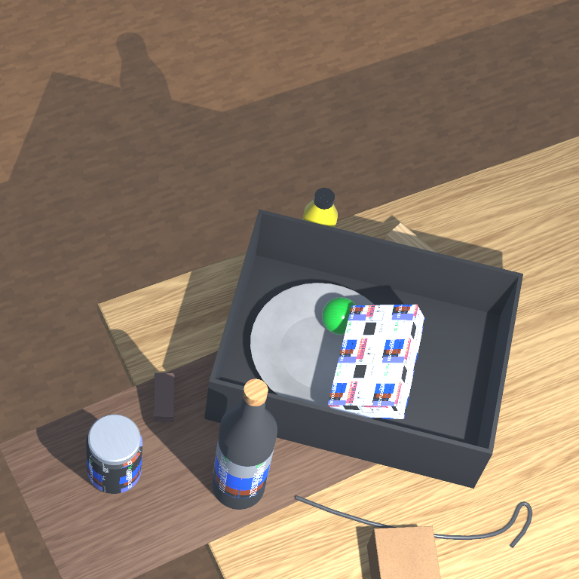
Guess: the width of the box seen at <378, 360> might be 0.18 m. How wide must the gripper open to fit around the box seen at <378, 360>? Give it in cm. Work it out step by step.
Distance: about 208.4 cm
Edge pixels: (340, 350), (415, 366)
Span in the image = sqrt((415 - 340)^2 + (366 - 350)^2) = 77 px
Focal length: about 1450 px
True span = distance * span in the image / focal length = 208.4 * 77 / 1450 = 11.1 cm
